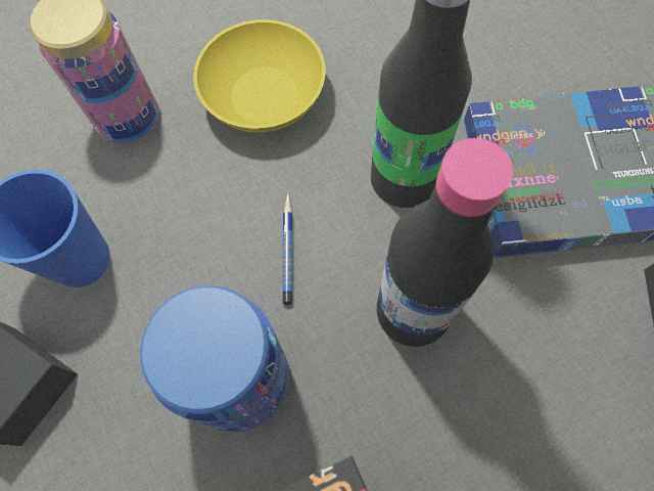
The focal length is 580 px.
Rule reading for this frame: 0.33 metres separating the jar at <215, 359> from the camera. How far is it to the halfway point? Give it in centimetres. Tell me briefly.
That would be 16.5 centimetres.
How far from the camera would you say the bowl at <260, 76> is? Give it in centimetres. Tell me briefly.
Depth: 54.3 centimetres.
